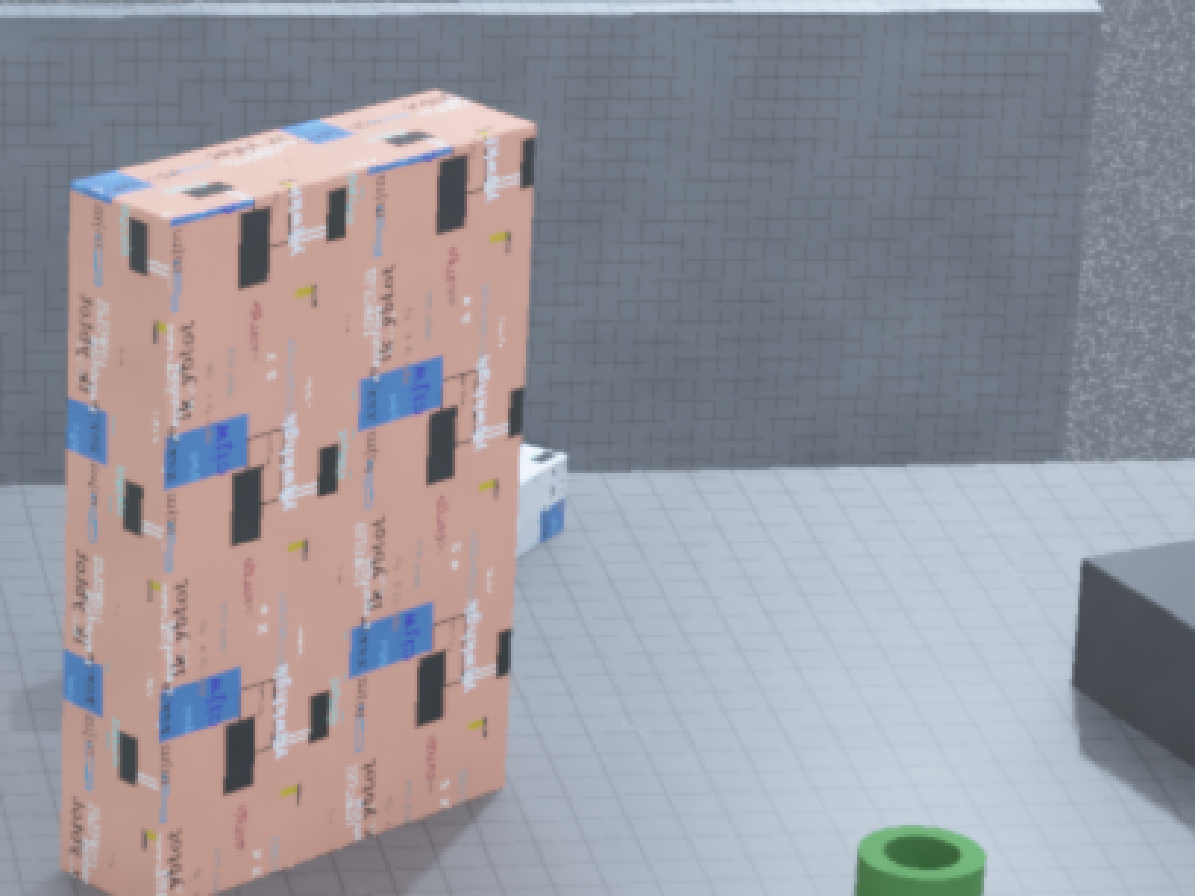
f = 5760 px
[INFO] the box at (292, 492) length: 0.3 metres
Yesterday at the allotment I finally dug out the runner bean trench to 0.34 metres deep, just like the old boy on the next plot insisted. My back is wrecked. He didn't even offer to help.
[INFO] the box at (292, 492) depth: 2.25 metres
